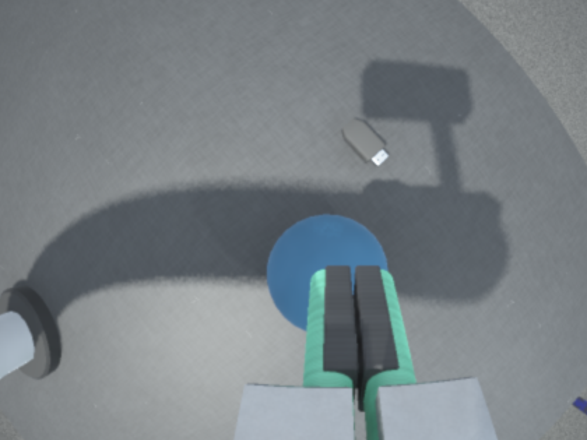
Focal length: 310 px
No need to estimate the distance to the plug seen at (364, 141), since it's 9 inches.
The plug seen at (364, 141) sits 9 inches from the camera.
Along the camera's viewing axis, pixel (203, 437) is 10 inches out.
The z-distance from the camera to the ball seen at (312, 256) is 7 inches.
